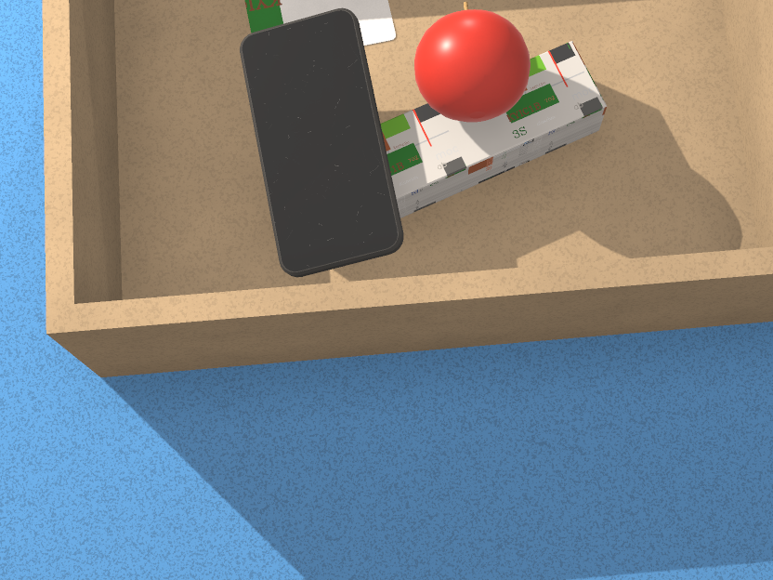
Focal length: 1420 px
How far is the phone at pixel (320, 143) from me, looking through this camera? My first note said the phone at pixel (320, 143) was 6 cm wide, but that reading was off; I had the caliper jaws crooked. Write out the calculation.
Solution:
Physical span ≈ 7.1 cm
Edge pixels: (259, 155), (381, 129)
Span in pixels = sqrt((381 - 259)^2 + (155 - 129)^2) = 125 px
Distance = focal length * physical span / span in pixels = 1420 * 7.1 / 125 = 80.7 cm
